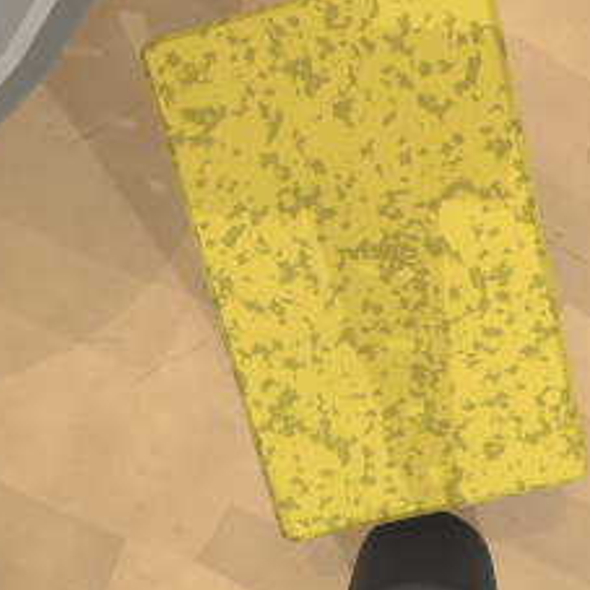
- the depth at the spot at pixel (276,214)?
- 150 mm.
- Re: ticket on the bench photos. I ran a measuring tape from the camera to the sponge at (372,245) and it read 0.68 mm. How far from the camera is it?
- Roughly 146 mm. The 0.68 mm figure must have the wrong number or unit.
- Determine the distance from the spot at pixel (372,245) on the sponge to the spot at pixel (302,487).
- 54 mm.
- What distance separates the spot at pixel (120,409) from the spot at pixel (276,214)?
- 80 mm.
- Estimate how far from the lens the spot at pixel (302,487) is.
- 151 mm.
